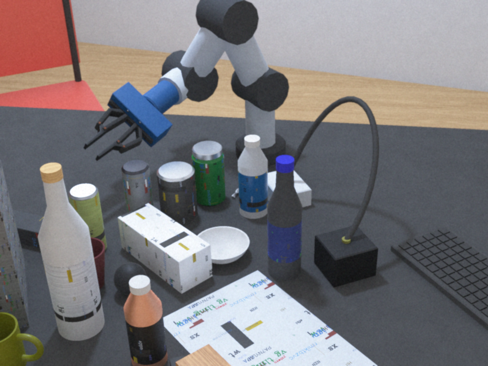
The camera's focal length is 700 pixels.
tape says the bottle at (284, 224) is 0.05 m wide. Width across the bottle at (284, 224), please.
0.05 m

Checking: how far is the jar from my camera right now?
1.212 m

